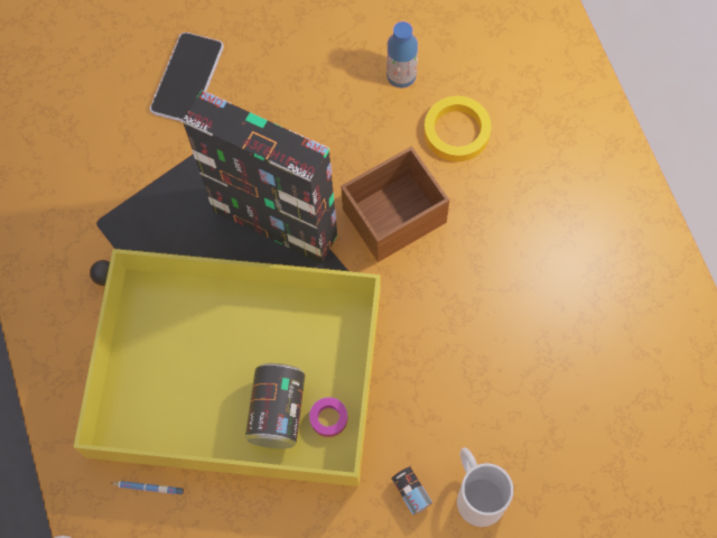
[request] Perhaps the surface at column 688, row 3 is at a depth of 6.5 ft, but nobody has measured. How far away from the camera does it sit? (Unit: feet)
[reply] 9 ft
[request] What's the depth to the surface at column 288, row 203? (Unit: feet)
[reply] 5.3 ft
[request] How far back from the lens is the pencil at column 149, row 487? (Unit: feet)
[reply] 5.5 ft
